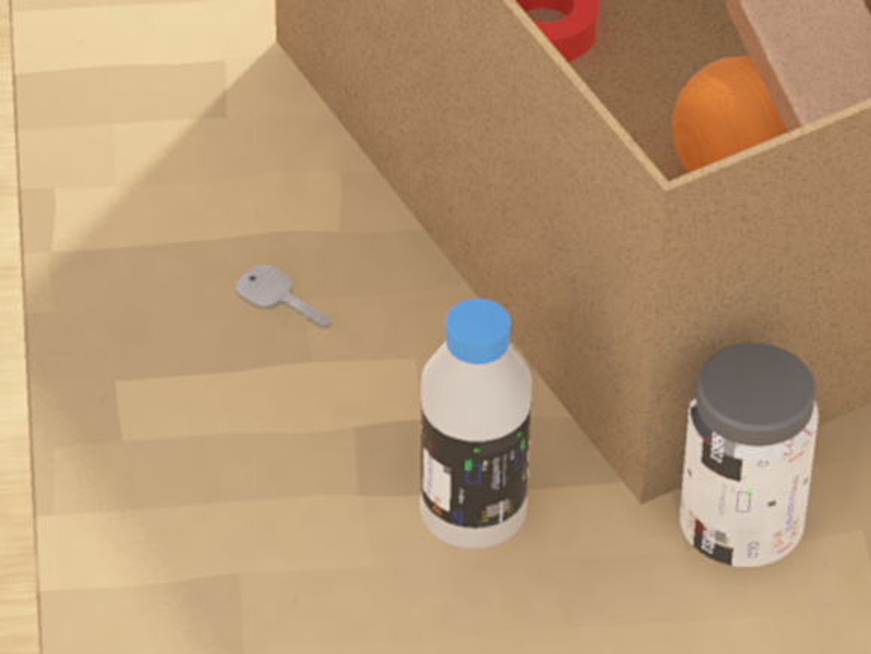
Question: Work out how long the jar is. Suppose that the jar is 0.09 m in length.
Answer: 0.09 m.

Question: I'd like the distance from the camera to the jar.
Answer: 1.48 m.

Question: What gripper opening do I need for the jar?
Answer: 0.05 m.

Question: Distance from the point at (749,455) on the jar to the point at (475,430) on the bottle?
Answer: 0.1 m.

